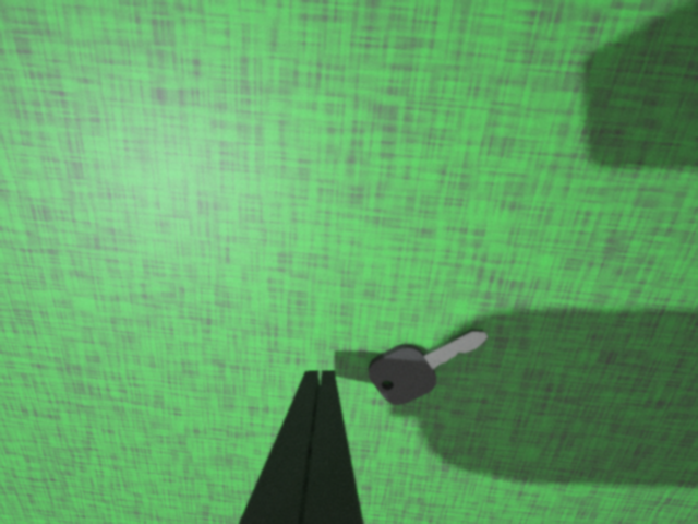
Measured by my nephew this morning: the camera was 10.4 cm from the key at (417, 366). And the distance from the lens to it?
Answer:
Depth: 10.4 cm.
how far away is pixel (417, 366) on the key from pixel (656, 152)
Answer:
8.6 cm
